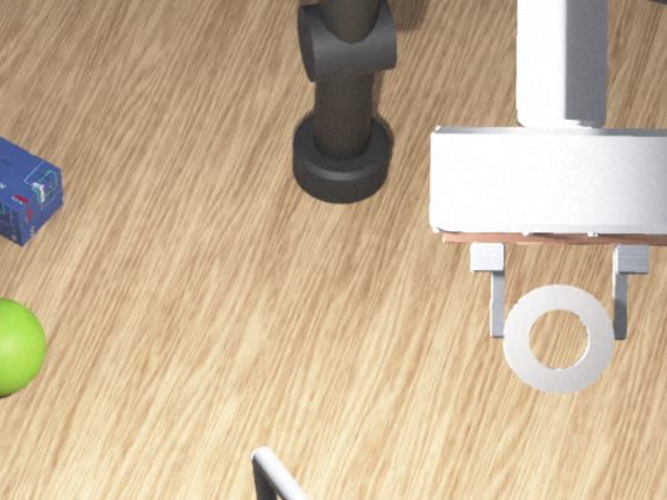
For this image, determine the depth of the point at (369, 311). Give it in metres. 1.77
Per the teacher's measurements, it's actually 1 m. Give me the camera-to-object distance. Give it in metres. 1
